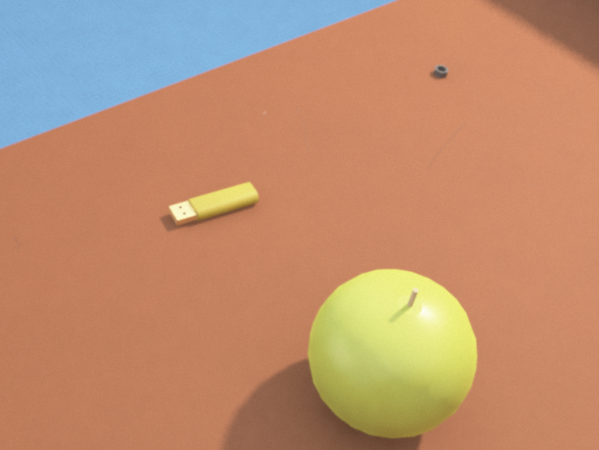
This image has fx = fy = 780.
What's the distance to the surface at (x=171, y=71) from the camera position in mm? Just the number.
1807
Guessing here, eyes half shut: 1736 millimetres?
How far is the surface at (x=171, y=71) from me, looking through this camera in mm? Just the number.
1807
